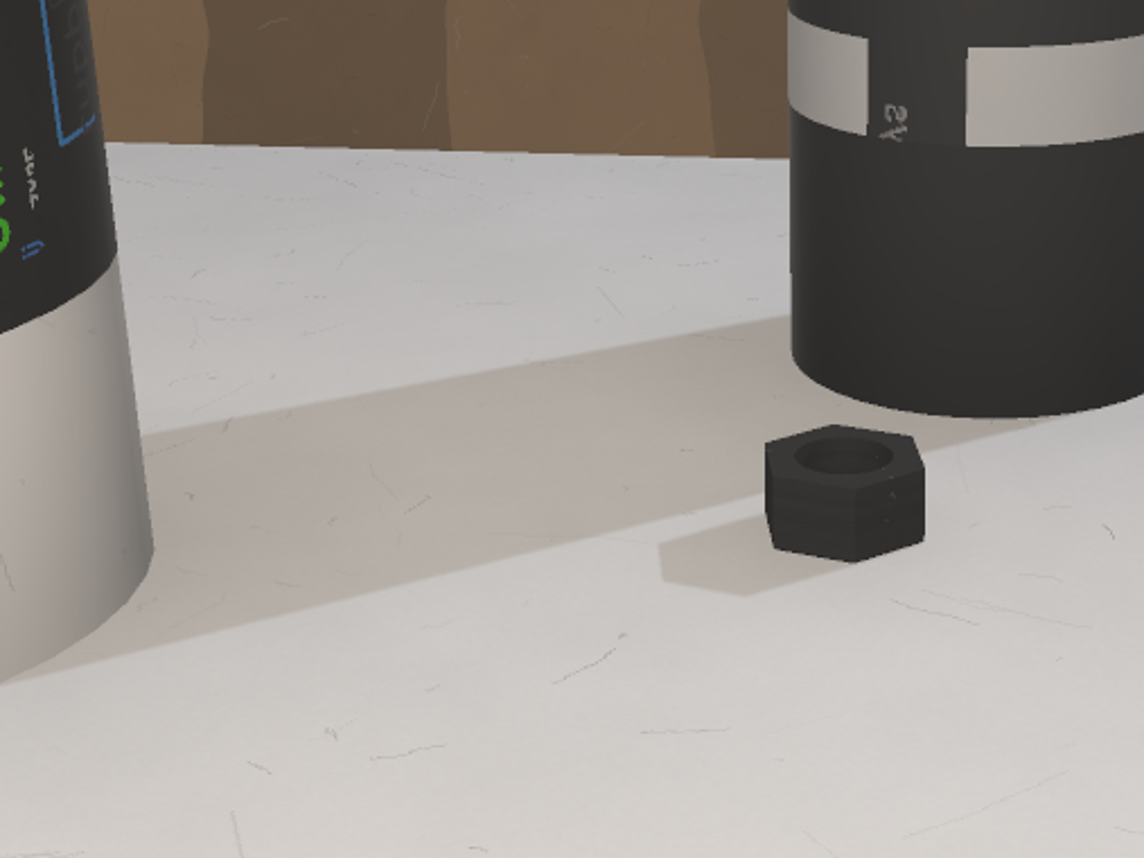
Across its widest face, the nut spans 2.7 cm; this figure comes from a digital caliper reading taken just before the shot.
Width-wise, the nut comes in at 2.7 cm.
